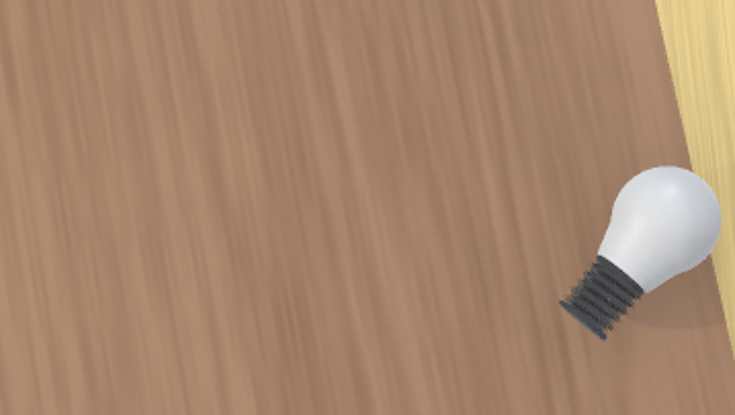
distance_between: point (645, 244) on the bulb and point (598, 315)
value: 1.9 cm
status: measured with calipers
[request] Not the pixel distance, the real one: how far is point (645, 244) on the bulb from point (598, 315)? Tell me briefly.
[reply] I get 1.9 cm.
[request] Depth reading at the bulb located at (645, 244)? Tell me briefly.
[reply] Depth: 24.7 cm.
